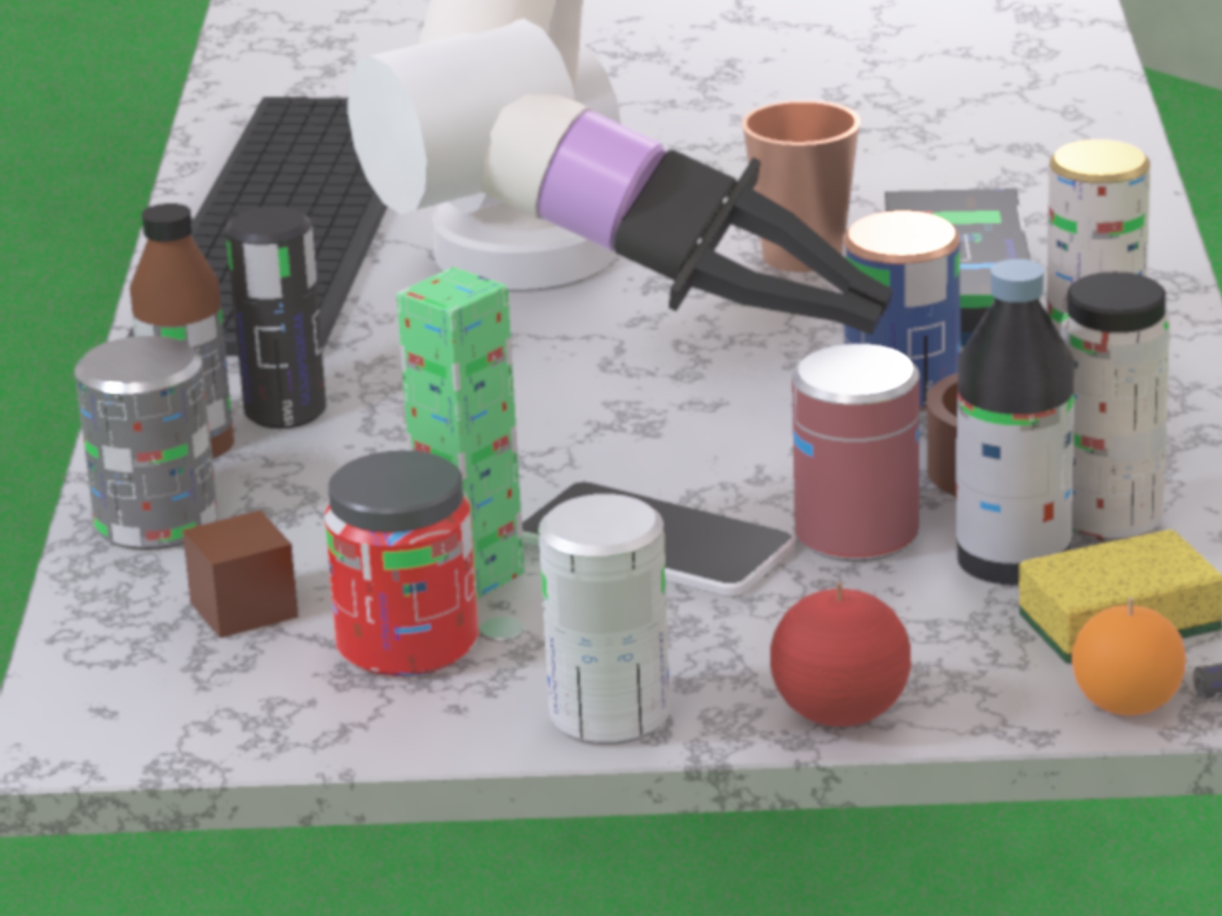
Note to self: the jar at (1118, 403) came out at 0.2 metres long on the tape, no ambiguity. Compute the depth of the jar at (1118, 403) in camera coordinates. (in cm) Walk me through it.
Actual size ≈ 20.0 cm (your figure)
Endpoints: (1116, 271), (1116, 539)
Apparent size = 539 - 271 = 268 px
Focal length ≈ 3620 px
Depth = focal length * actual size / apparent size = 3620 * 20.0 / 268 = 270.1 cm
